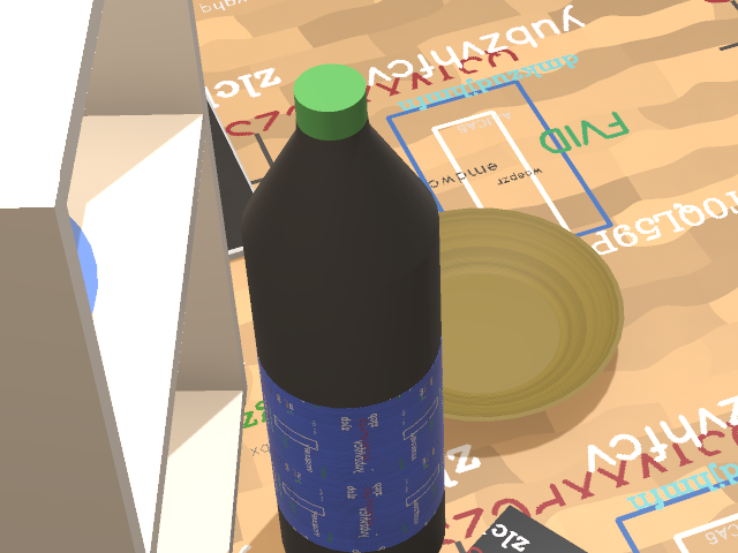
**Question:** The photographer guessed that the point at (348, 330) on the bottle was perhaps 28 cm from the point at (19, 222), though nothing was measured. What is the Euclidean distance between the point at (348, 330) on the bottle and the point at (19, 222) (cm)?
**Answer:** 27.3

